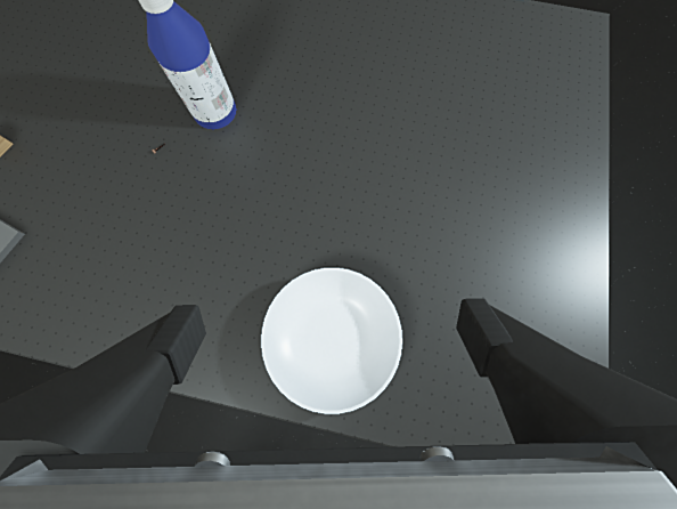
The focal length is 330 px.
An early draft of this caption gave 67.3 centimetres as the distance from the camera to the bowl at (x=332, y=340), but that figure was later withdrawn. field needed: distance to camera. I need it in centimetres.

Maybe 37.5 centimetres.

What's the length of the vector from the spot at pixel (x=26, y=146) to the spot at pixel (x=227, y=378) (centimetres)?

Looks like 41.7 centimetres.

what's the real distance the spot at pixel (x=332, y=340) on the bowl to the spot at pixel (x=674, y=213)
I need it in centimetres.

Straight line: 158.9 centimetres.

